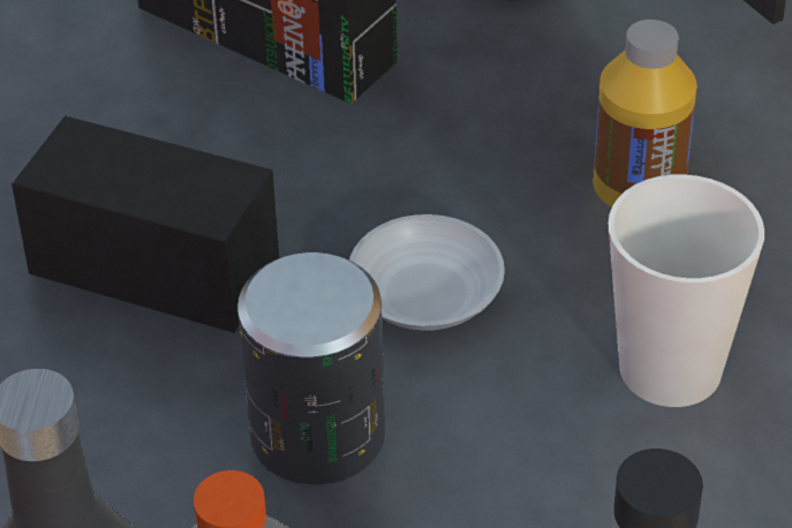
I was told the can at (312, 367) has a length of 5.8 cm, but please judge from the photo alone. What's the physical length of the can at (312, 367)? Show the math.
Distance ~ 106.7 cm
Edges: (307, 252), (317, 484)
Span in the image = sqrt((317 - 307)**2 + (484 - 252)**2) = 232 px
Focal length ~ 2020 px
Real span = distance * span in the image / focal length = 106.7 * 232 / 2020 = 12.3 cm
